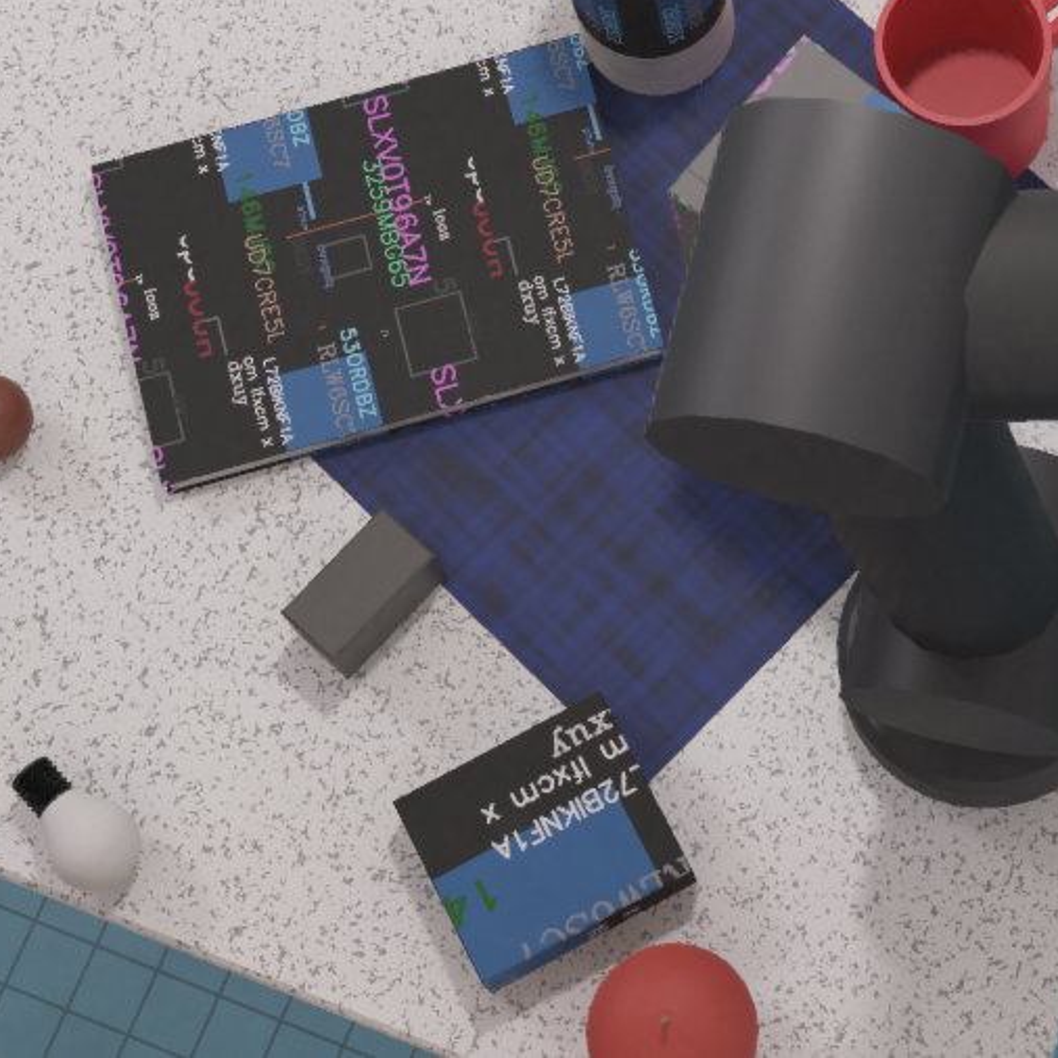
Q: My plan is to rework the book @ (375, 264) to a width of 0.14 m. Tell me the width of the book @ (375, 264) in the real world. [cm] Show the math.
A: Depth: about 139.9 cm
Endpoints: (327, 103), (415, 425)
Size in pixels = sqrt((415 - 327)^2 + (425 - 103)^2) = 334 px
Focal length: about 3690 px
Physical size = depth * size in pixels / focal length = 139.9 * 334 / 3690 = 12.7 cm
